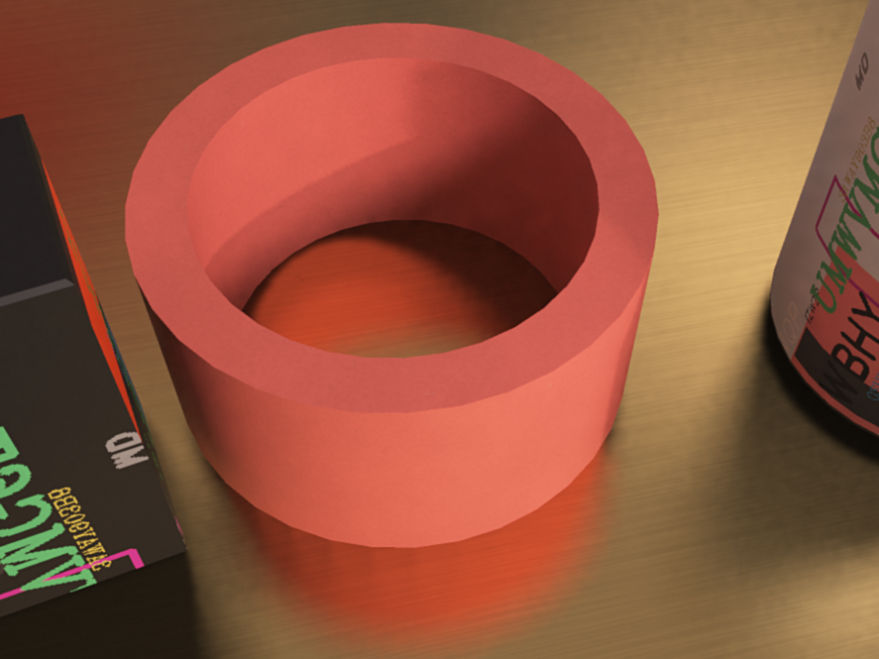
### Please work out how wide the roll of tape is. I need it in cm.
My estimate is 10 cm.

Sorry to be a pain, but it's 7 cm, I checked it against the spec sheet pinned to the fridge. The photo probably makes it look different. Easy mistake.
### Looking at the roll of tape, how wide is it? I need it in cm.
7 cm wide.

